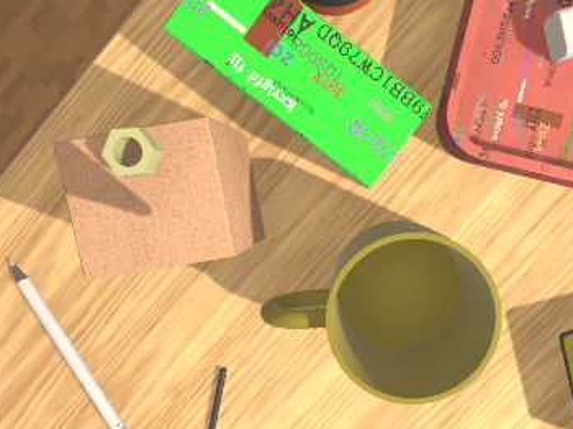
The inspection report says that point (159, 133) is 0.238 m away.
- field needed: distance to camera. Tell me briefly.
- According to the information above, 0.238 m.
